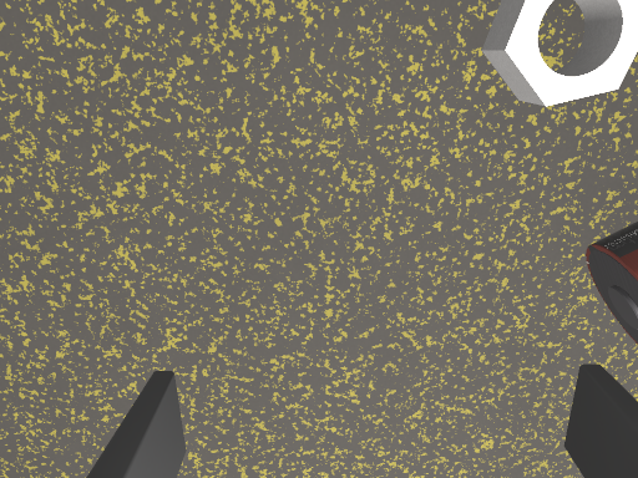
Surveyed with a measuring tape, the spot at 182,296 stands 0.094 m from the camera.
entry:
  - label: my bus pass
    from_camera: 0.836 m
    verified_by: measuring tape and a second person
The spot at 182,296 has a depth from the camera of 0.094 m.
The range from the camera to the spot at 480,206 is 0.089 m.
